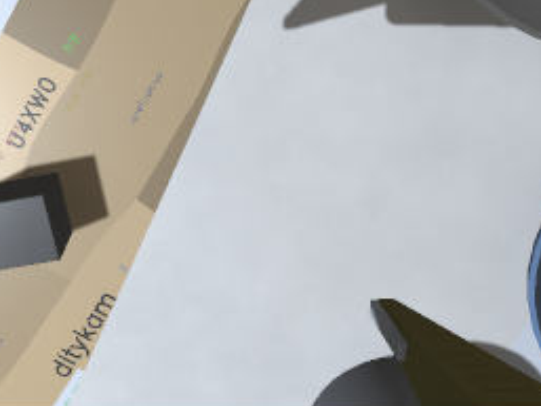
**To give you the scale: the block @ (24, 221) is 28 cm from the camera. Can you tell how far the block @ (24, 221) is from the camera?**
28 cm.

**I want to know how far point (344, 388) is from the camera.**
Approx. 36 cm.

